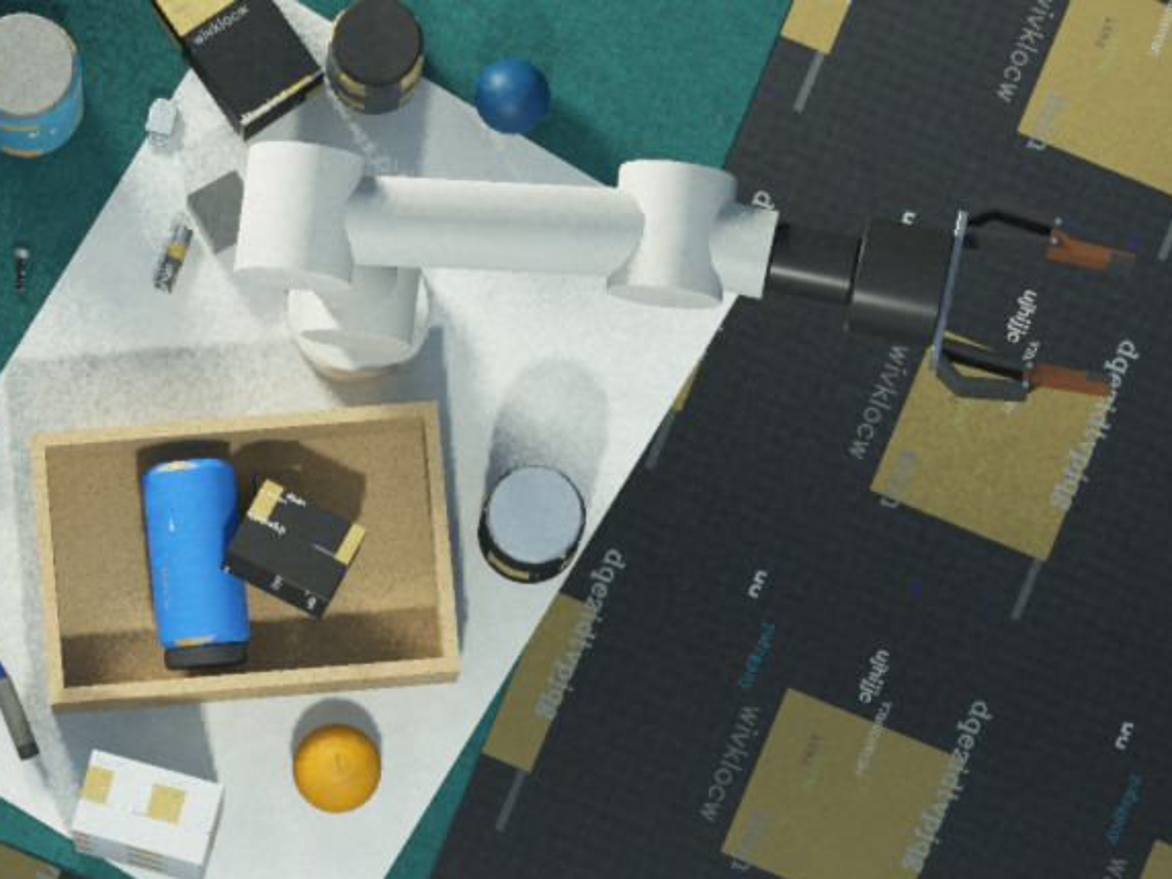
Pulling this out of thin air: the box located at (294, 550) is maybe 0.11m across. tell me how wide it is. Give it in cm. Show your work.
Depth: about 506.9 cm
Opposite edges: (242, 524), (345, 575)
Size in the image = sqrt((345 - 242)^2 + (575 - 524)^2) = 115 px
Focal length: about 6950 px
Actual size = depth * size in the image / focal length = 506.9 * 115 / 6950 = 8.4 cm
